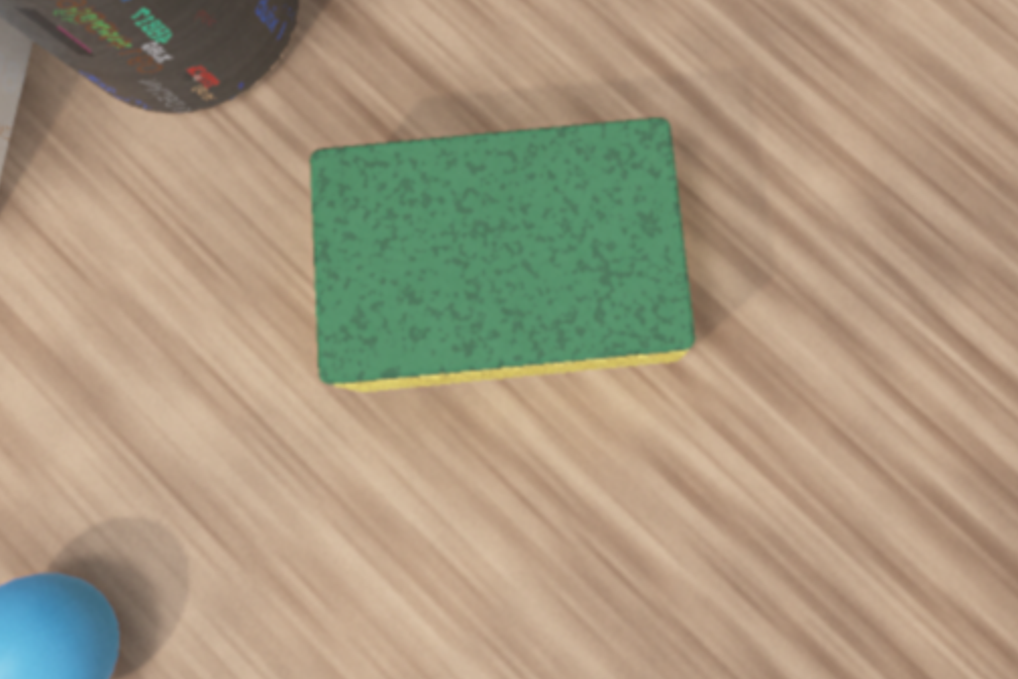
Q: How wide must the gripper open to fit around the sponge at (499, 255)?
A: 6.5 cm or so.
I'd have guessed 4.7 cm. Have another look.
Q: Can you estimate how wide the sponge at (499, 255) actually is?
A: My estimate is 6.5 cm.
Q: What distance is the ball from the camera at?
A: Estimated at 23.3 cm.
